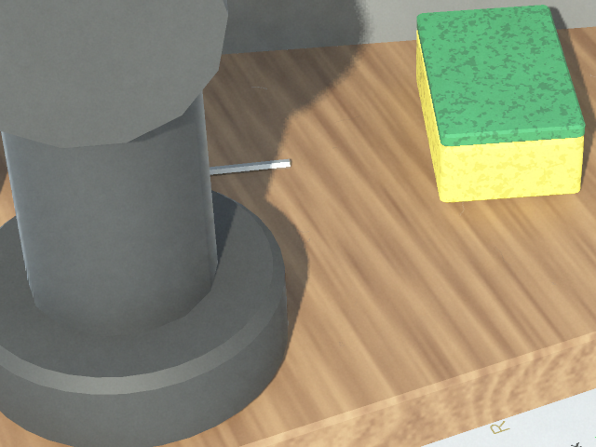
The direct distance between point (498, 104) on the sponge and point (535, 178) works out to 1.3 inches.
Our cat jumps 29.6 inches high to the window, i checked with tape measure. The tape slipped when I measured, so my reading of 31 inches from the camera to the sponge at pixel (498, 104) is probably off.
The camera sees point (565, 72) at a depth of 29 inches.
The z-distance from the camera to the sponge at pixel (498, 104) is 28.4 inches.
